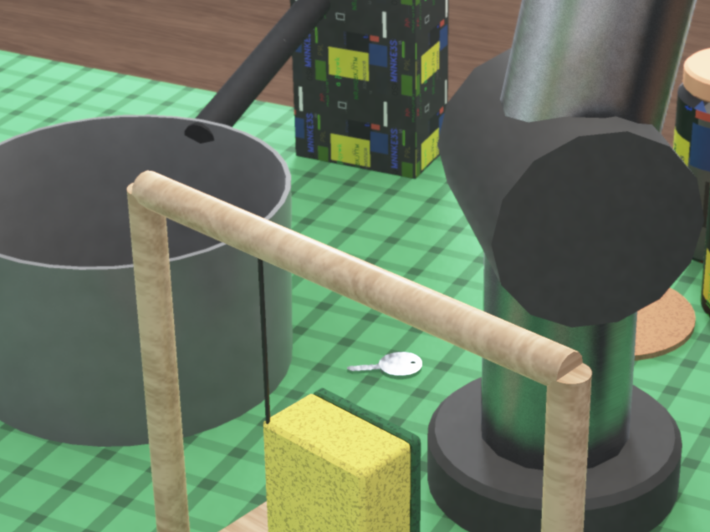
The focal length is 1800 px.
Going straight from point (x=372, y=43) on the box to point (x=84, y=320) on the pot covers 38.3cm.
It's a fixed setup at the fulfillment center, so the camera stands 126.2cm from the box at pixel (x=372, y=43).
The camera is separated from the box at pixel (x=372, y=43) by 126.2cm.
